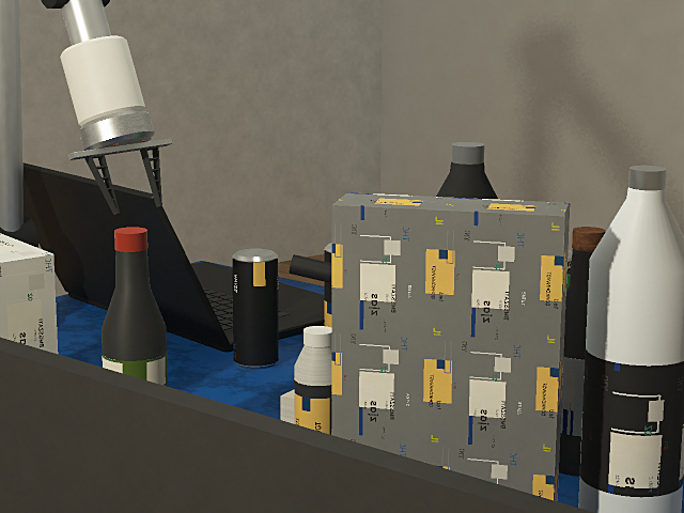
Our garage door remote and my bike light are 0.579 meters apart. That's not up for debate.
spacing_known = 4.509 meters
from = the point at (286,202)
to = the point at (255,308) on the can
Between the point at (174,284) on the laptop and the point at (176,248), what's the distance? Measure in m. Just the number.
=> 0.106
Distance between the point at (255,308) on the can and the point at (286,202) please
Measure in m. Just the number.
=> 4.509
